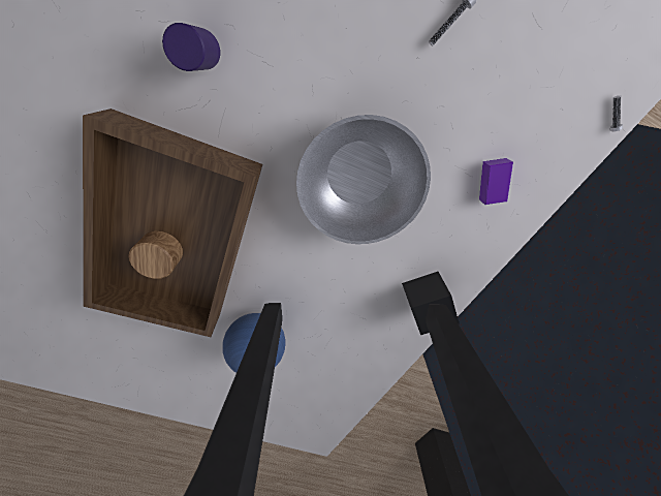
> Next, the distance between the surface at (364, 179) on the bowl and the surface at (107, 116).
I get 20.5 cm.
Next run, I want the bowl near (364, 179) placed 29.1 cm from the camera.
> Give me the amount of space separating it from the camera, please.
28.2 cm, roughly.
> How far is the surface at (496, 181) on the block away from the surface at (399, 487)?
About 223.9 cm.
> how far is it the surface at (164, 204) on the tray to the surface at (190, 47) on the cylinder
It's about 14.1 cm.
